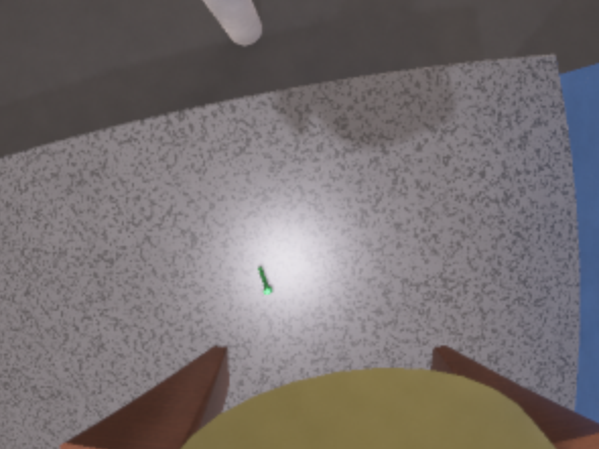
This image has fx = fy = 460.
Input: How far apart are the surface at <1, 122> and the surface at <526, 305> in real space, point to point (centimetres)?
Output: 144.4cm
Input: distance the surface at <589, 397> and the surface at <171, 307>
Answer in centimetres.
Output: 77.4cm
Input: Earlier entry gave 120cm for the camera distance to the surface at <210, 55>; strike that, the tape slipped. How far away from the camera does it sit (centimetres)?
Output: 115cm
